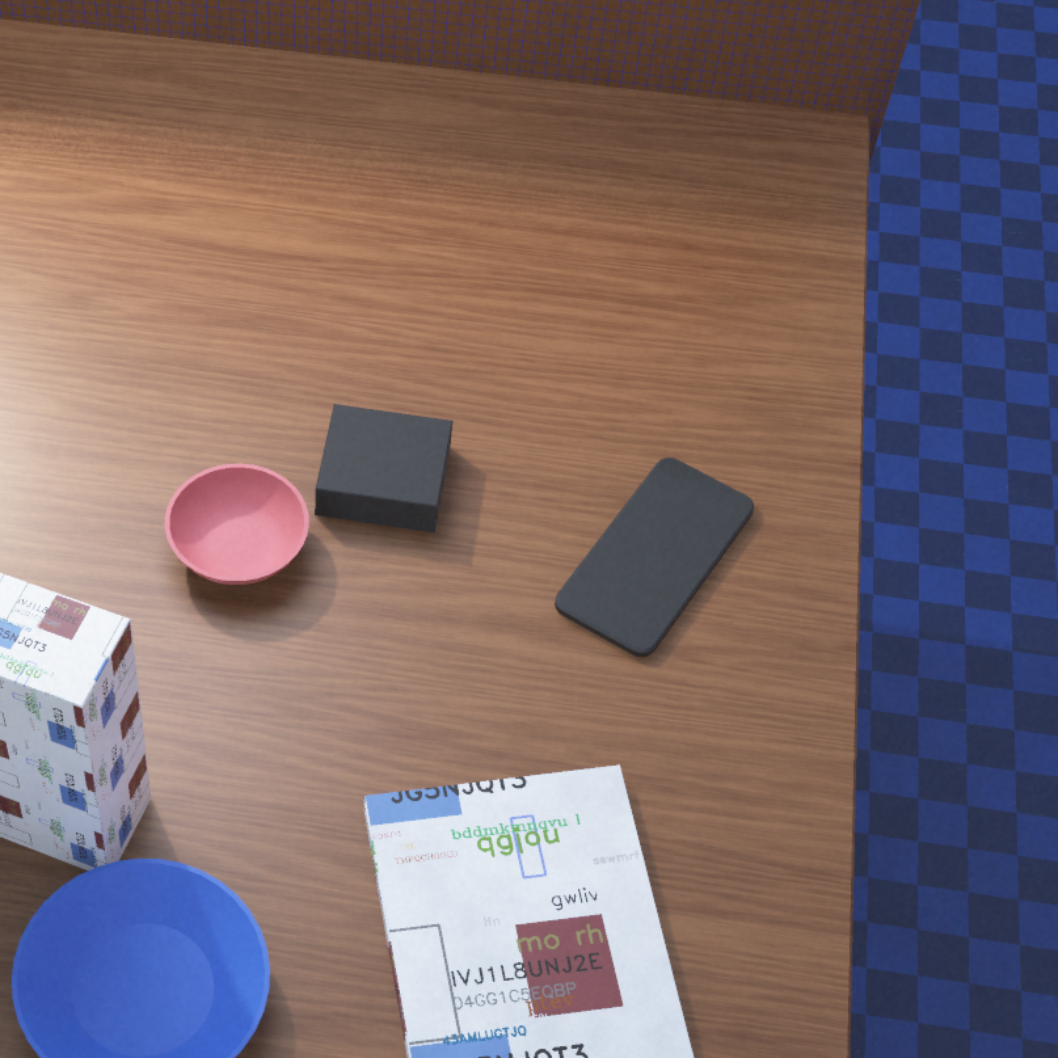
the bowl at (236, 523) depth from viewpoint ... 1.41 m
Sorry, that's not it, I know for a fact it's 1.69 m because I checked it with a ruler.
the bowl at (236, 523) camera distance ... 1.69 m
